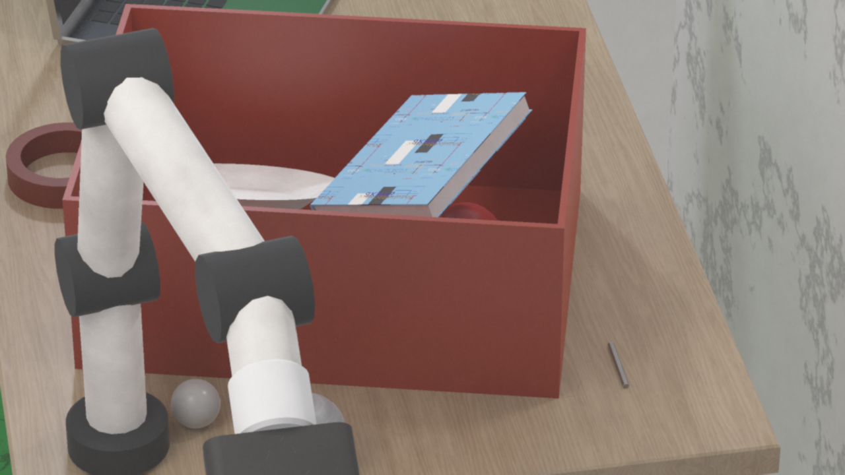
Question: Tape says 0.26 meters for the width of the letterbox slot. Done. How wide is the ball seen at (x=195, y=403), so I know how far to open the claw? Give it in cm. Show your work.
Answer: Distance ≈ 270.8 cm
Edge pixels: (171, 403), (220, 403)
Size in pixels = 220 - 171 = 49 px
Focal length ≈ 3380 px
Actual size = distance × size in pixels / focal length = 270.8 × 49 / 3380 = 3.9 cm
